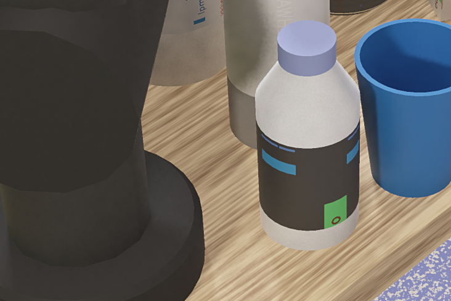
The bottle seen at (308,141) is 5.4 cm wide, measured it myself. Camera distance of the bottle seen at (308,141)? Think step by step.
True size = 5.4 cm (as stated)
Opposite edges: (256, 135), (359, 135)
Apparent size = 359 - 256 = 103 px
Focal length ≈ 1560 px
Distance from the camera = focal length × true size / apparent size = 1560 × 5.4 / 103 = 81.8 cm
